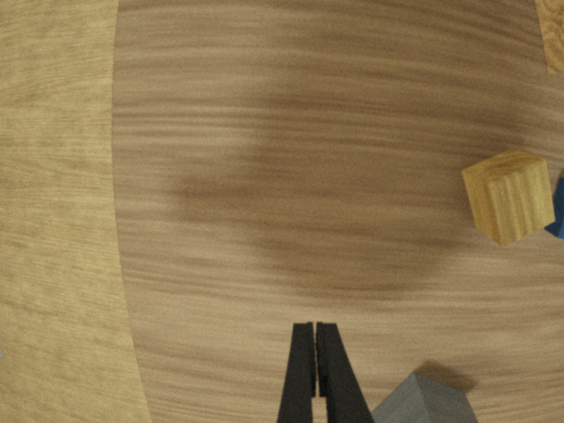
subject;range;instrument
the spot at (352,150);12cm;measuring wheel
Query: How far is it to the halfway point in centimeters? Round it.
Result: 6
